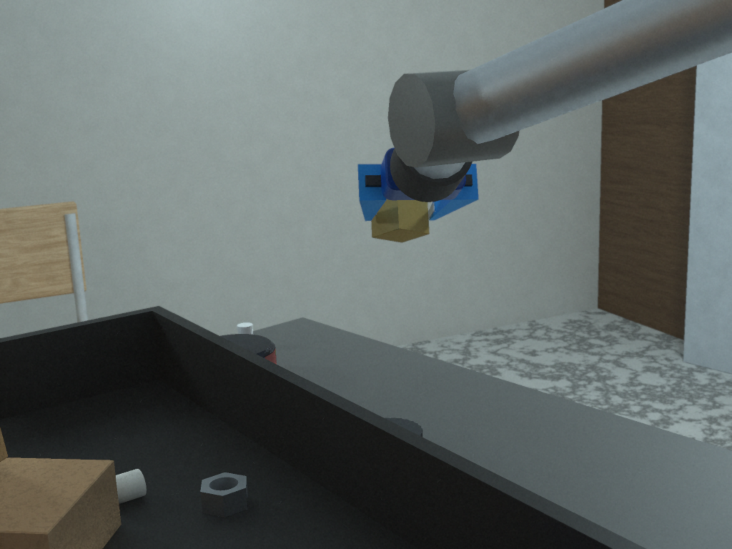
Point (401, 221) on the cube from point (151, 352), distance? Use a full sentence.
The 3D distance between point (401, 221) on the cube and point (151, 352) comes to 28.5 cm.

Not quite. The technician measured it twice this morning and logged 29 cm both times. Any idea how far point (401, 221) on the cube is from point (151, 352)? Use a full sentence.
The segment joining point (401, 221) on the cube and point (151, 352) has a length of 29 cm.

